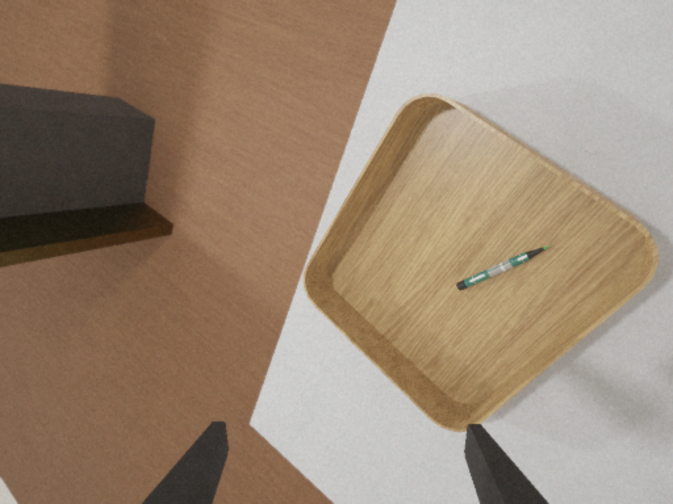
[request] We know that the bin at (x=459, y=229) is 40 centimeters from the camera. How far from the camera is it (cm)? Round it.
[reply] 40 centimeters
